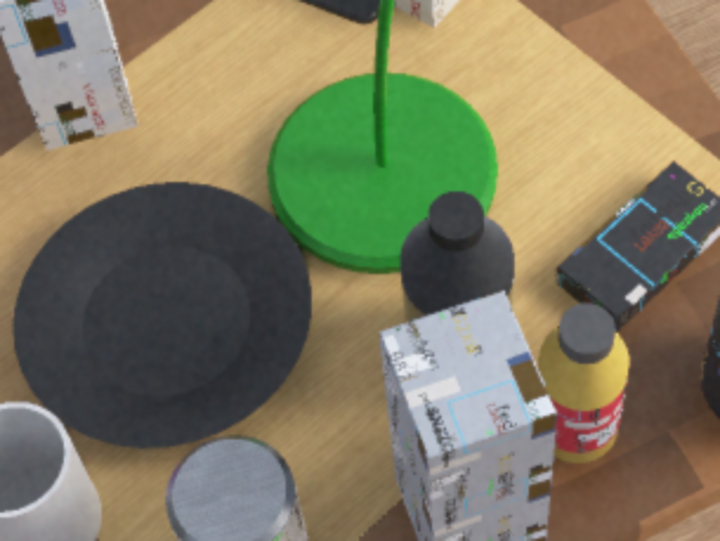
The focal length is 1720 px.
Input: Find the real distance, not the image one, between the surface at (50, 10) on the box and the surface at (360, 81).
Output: 214 mm
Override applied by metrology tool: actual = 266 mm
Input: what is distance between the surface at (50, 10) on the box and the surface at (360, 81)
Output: 266 mm
